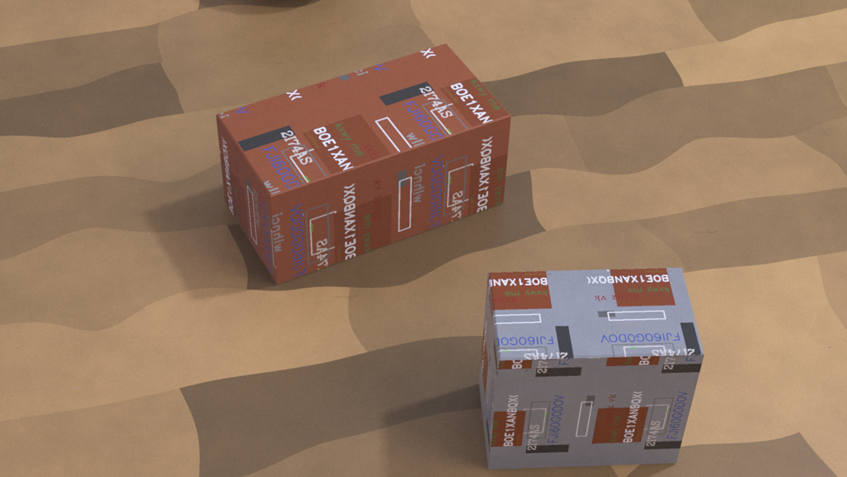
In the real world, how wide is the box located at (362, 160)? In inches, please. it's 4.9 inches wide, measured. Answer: 4.9 inches
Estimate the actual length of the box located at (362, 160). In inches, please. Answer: around 8.4 inches
